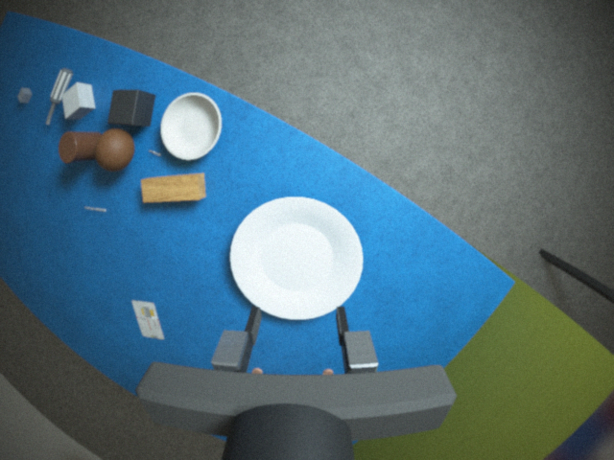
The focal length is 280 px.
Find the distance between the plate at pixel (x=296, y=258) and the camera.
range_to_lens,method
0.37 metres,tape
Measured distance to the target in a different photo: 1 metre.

That's 0.37 metres.

